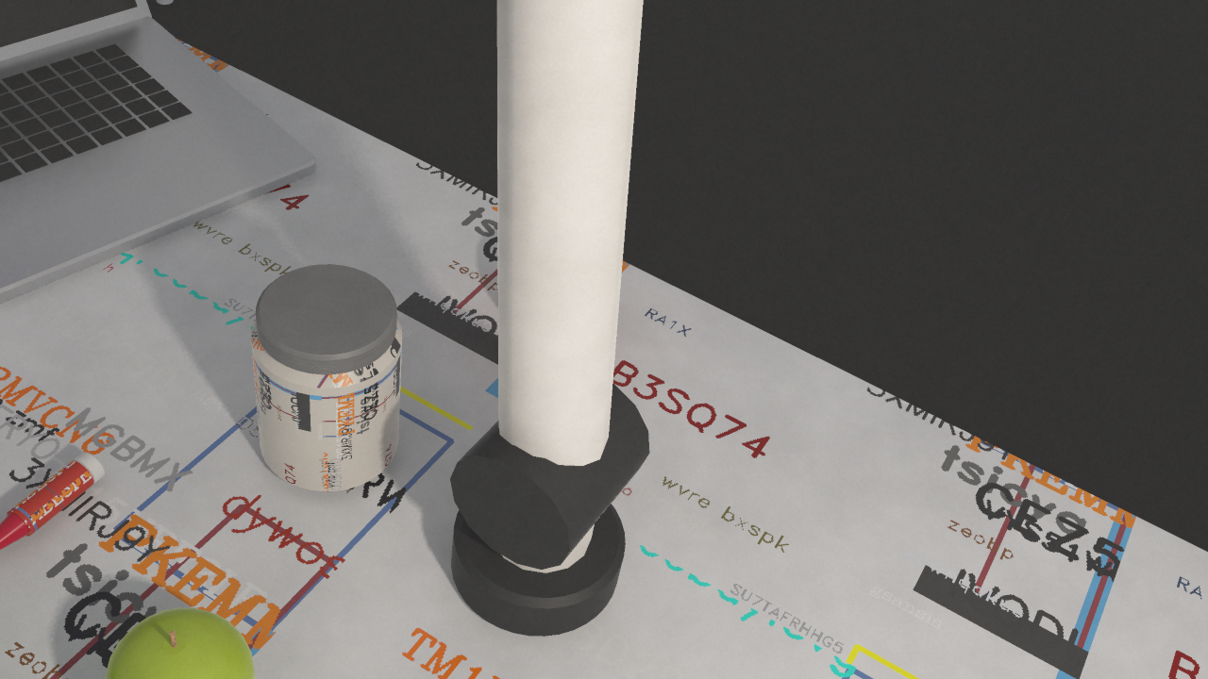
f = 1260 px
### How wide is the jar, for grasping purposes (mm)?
The span of the jar from edge to edge is 78 mm.

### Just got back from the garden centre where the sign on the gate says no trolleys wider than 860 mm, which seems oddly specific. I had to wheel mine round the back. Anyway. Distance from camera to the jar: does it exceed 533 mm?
yes

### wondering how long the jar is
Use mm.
The span of the jar along its longest direction is 131 mm.

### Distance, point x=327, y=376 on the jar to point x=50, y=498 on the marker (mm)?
Measured in 3D, the distance from point x=327, y=376 on the jar to point x=50, y=498 on the marker is 171 mm.

